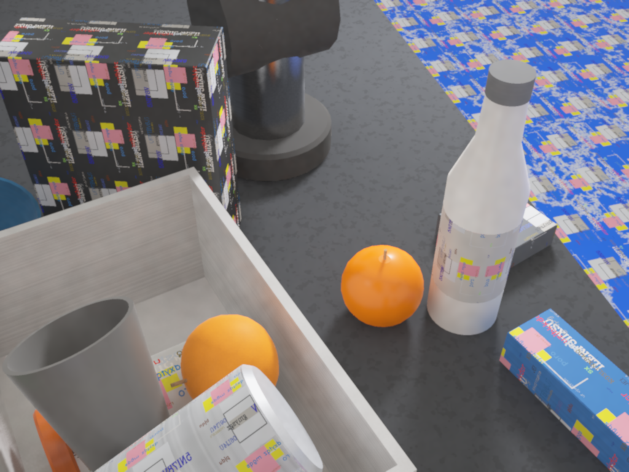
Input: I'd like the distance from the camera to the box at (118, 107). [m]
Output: 0.544 m
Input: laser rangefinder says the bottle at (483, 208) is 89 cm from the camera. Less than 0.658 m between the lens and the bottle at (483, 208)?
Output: no
